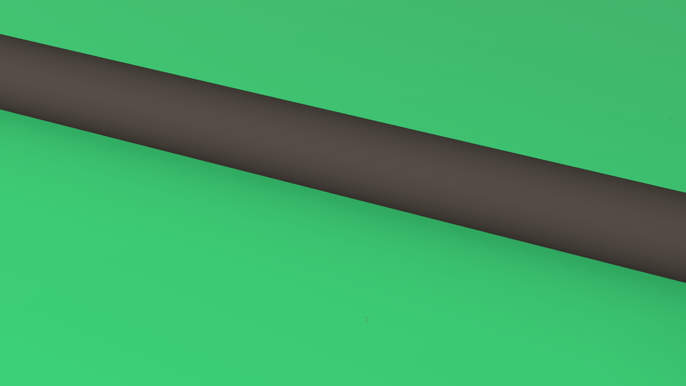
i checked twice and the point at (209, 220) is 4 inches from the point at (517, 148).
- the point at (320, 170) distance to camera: 14 inches
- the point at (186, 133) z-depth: 14 inches
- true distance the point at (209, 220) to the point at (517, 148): 4 inches
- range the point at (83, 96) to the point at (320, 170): 3 inches
